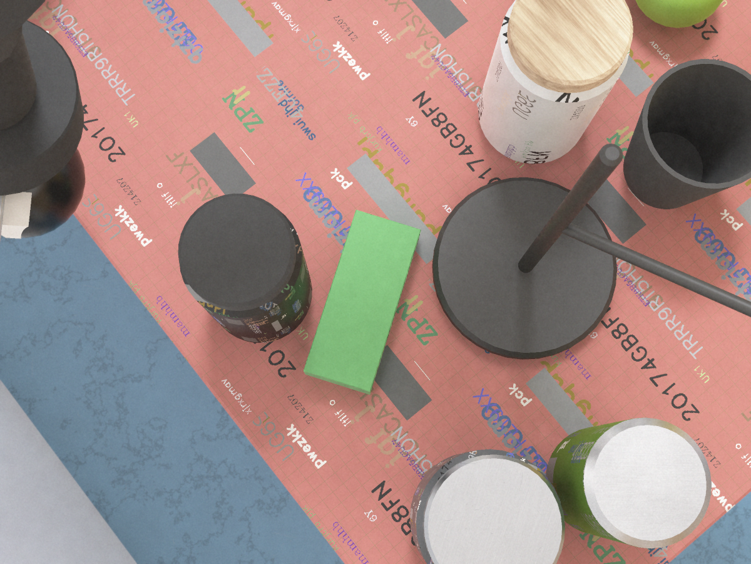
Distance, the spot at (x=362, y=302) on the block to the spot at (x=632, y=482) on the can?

201 millimeters

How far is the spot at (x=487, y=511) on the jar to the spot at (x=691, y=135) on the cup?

296 millimeters

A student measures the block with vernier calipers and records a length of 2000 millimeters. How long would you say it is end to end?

Roughly 108 millimeters. The 2000 millimeters figure must have the wrong number or unit.

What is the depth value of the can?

526 millimeters

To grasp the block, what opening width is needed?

43 millimeters

